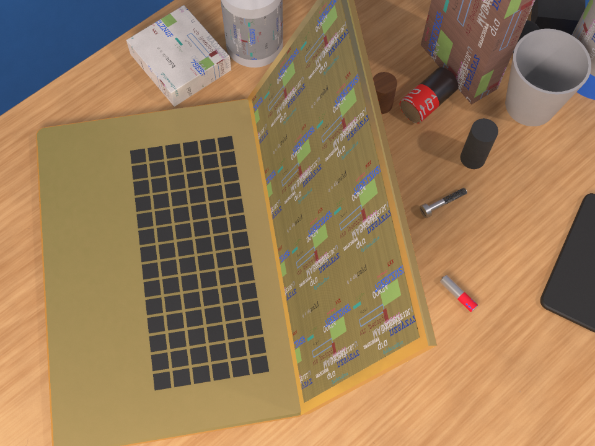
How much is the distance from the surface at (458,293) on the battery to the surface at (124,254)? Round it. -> 0.34 m.
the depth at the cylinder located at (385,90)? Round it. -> 0.9 m.
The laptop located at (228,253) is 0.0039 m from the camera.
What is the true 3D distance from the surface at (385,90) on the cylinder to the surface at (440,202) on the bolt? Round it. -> 0.13 m.
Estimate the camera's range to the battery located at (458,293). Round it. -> 0.84 m.
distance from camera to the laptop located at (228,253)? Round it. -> 0.0039 m can't be right. It looks like about 0.86 m.
